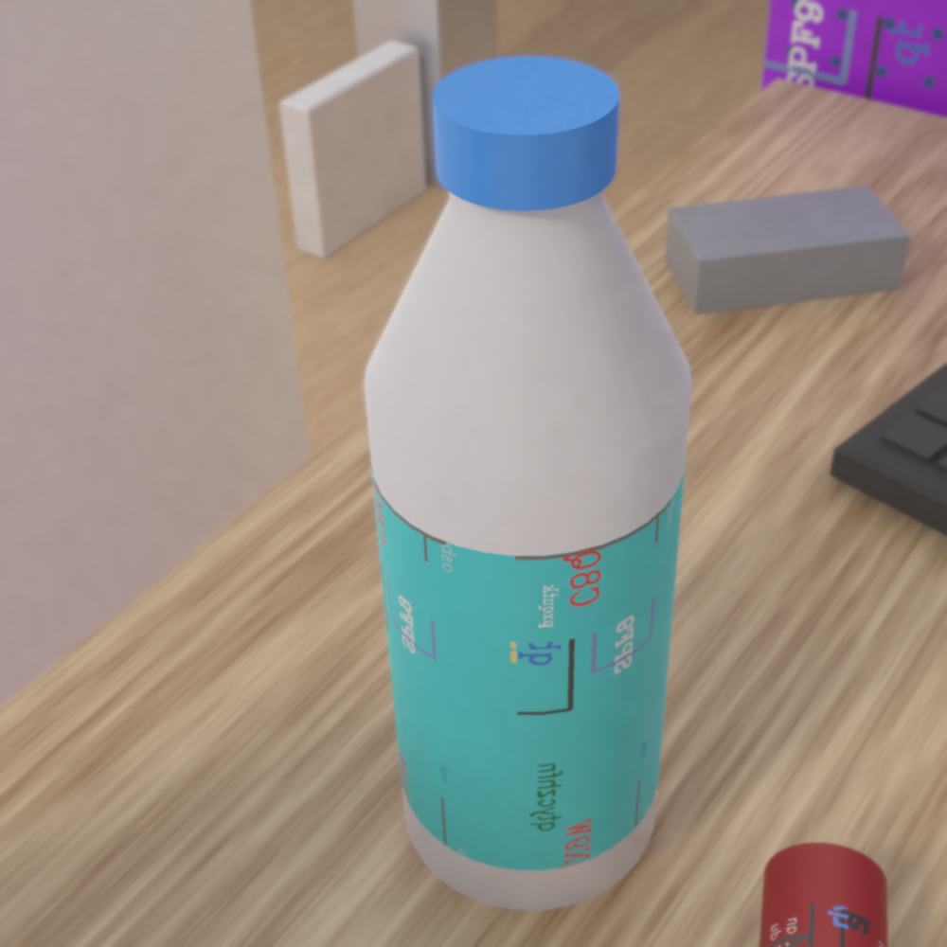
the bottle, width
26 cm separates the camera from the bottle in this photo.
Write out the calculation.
Depth ≈ 26.0 cm (as stated)
Endpoints: (372, 470), (682, 495)
Span in the image = √((682 - 372)² + (495 - 470)²) = 311 px
Focal length ≈ 1410 px
True span = depth · span in the image / focal length = 26.0 · 311 / 1410 = 5.7 cm
